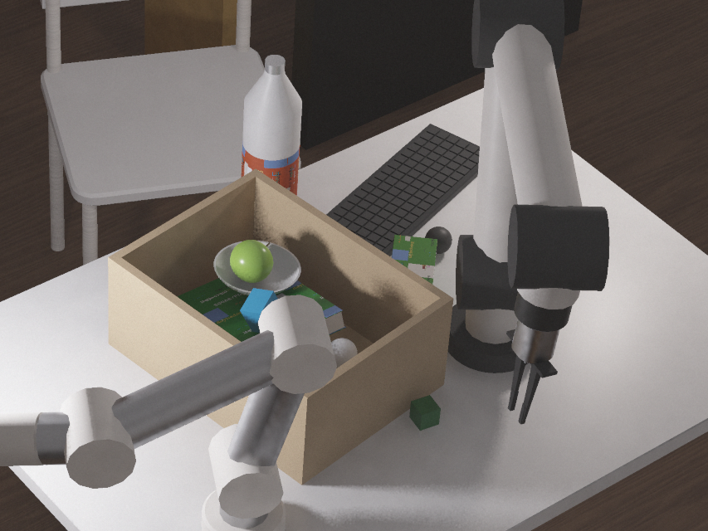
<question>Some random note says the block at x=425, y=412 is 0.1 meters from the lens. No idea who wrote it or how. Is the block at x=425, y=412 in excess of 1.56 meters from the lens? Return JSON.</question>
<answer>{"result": true}</answer>
